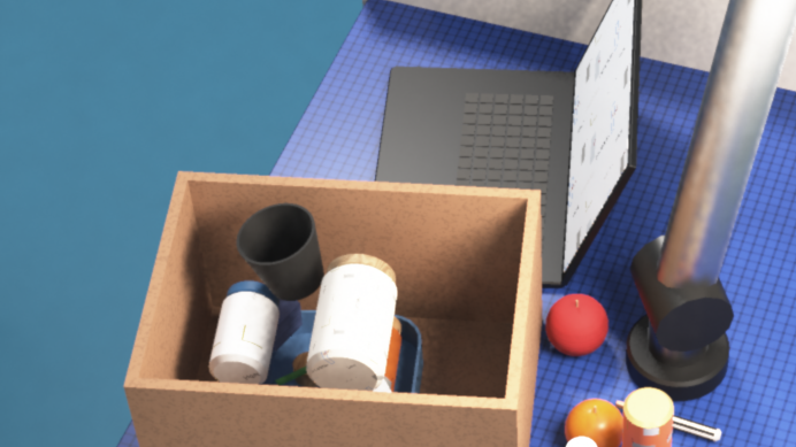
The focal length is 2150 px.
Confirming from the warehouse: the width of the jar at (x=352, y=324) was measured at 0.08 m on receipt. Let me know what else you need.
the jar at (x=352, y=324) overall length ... 0.15 m
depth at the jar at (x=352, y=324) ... 2.25 m
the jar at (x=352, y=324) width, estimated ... 0.08 m
